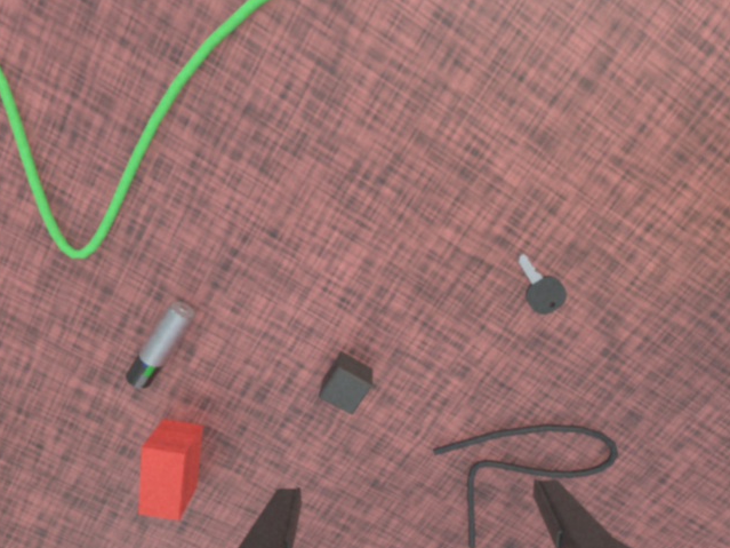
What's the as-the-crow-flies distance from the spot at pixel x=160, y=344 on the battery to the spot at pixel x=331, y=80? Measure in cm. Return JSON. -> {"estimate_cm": 20.3}
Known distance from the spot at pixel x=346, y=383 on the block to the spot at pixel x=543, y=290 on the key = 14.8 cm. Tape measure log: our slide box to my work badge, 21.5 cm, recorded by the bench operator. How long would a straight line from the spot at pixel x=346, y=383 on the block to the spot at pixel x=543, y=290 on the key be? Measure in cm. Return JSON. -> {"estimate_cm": 14.8}
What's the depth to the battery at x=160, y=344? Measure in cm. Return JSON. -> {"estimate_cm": 31.3}
